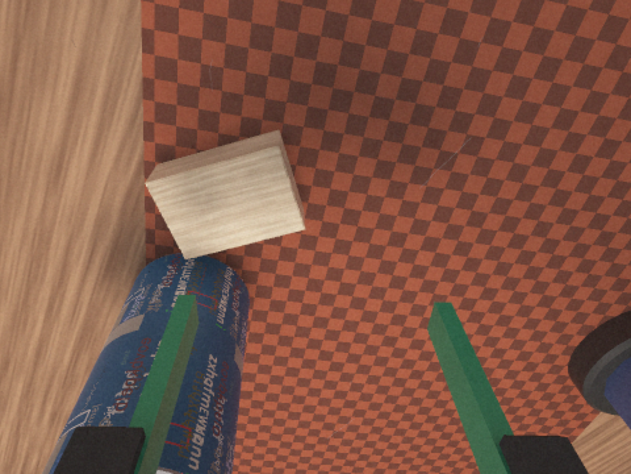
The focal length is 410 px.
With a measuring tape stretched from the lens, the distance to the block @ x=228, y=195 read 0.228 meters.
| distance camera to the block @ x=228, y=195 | 0.228 meters. |
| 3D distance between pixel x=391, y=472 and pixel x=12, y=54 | 0.487 meters. |
